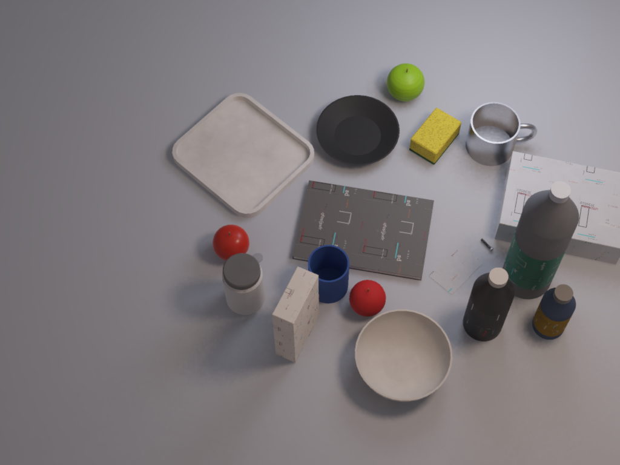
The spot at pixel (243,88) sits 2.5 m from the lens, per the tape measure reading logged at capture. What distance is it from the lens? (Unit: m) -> 2.5
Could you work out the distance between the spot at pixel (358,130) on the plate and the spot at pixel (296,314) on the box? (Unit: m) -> 0.59
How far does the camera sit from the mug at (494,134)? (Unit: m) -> 2.43
